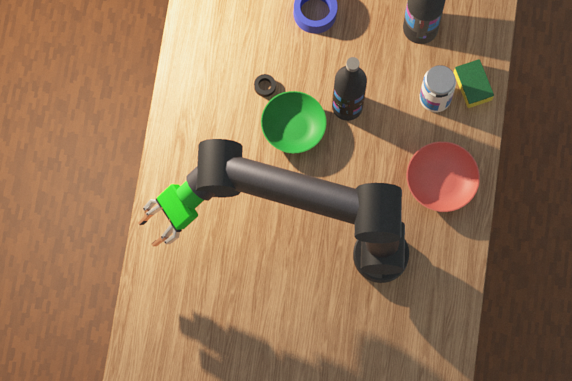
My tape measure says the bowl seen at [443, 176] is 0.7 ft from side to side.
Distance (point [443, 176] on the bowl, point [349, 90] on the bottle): 1.4 ft
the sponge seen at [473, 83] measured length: 0.4 ft
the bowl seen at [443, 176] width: 0.7 ft
